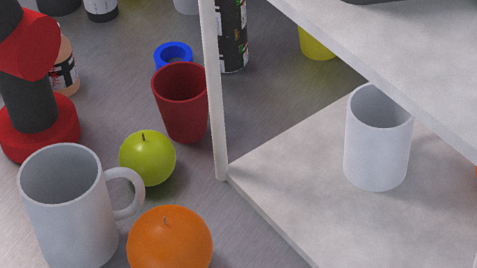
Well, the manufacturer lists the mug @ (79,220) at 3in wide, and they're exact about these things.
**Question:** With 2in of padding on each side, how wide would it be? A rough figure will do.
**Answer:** 7in.

